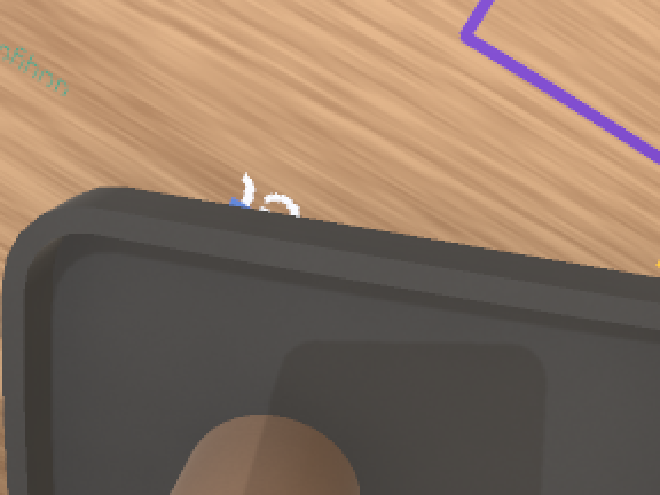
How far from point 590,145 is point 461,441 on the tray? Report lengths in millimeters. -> About 49 mm
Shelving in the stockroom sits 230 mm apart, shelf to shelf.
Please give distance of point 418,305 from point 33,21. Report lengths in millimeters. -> About 72 mm
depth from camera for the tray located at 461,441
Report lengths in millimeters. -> About 134 mm
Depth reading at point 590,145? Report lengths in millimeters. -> About 123 mm
